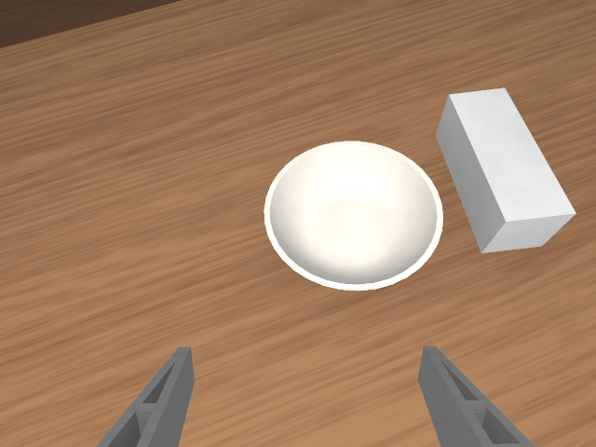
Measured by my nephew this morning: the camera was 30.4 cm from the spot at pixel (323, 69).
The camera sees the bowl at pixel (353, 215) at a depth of 22.7 cm.
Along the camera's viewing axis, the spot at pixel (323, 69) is 30.4 cm out.
